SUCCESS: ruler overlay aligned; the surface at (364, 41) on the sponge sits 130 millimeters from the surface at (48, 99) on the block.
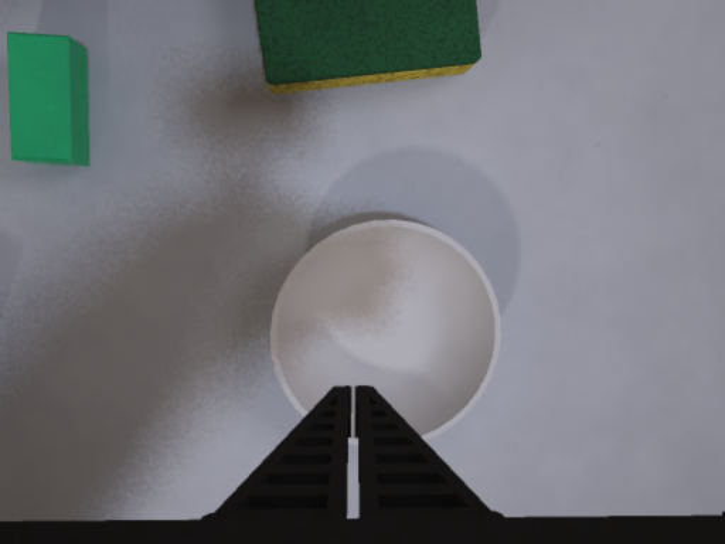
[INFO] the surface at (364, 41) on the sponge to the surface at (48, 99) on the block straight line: 130 millimeters.
